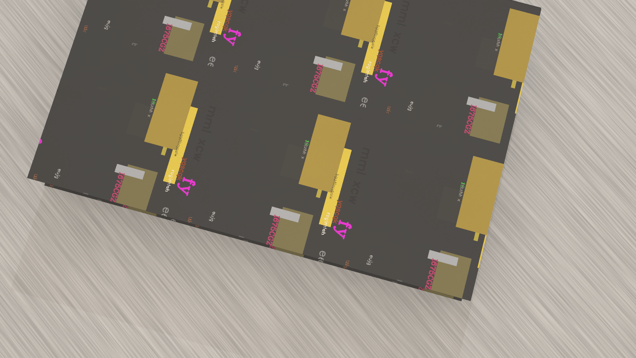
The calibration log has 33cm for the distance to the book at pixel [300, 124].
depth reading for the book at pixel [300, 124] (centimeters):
33
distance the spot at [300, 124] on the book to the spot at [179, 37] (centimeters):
6.5
